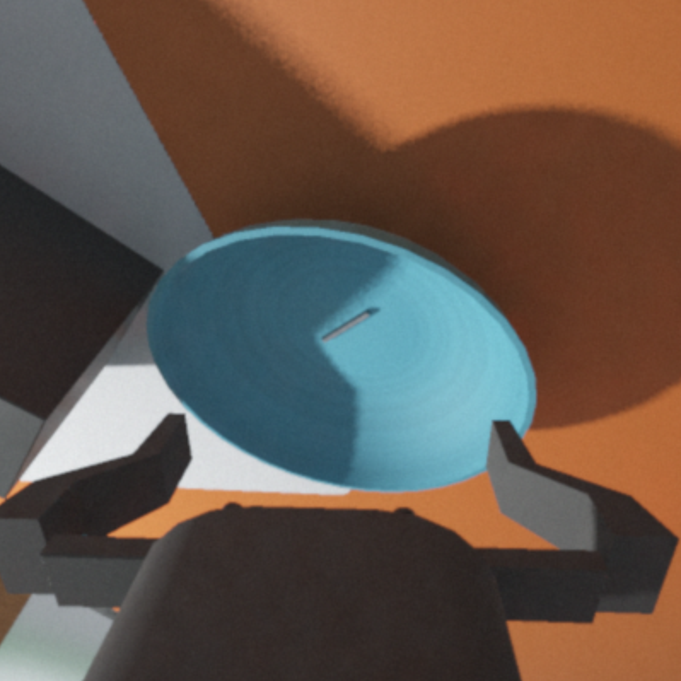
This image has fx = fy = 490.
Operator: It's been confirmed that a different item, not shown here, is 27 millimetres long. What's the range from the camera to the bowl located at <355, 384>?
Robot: Around 290 millimetres
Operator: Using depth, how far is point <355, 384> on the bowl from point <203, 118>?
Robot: Around 161 millimetres
